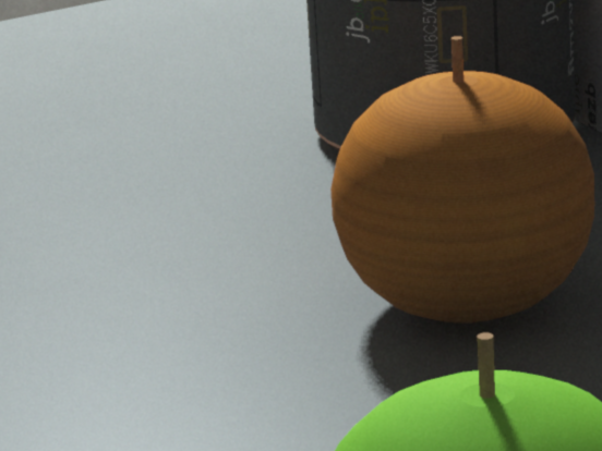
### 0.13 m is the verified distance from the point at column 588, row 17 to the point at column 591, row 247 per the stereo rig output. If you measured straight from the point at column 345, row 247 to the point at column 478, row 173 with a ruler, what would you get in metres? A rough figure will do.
I get 0.06 m.

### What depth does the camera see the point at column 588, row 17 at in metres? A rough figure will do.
The depth is 0.87 m.

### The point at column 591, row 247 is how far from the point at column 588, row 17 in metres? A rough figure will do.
You said it's 0.13 m.

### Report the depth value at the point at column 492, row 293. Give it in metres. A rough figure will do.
0.69 m.

